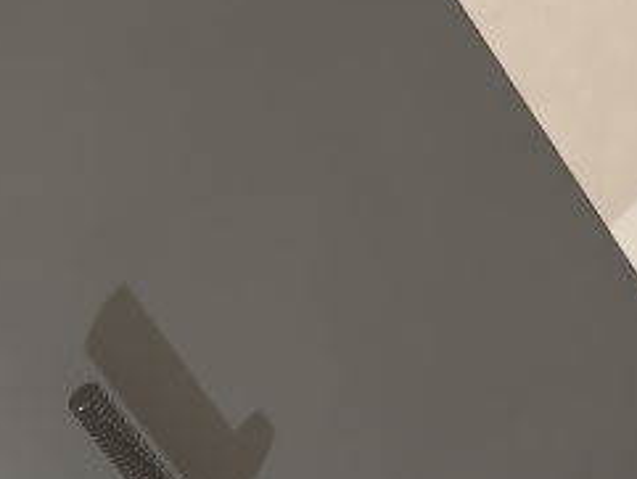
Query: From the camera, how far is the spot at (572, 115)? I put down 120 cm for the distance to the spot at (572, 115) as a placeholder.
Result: ~124.5 cm.
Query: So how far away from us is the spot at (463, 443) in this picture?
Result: ~32.1 cm.
